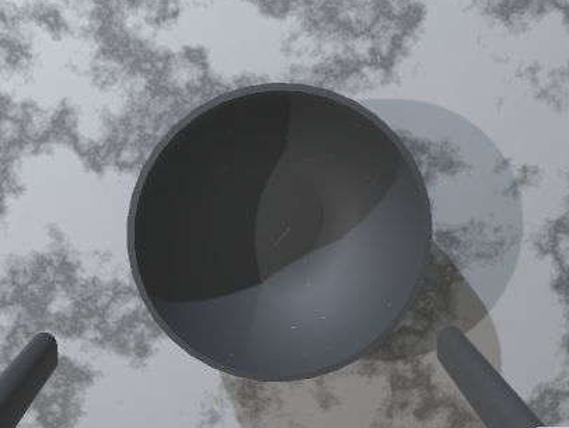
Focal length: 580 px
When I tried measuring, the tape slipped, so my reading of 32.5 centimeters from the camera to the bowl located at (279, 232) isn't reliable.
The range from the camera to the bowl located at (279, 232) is 29 centimeters.
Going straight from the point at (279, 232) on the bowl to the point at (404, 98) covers 8.9 centimeters.
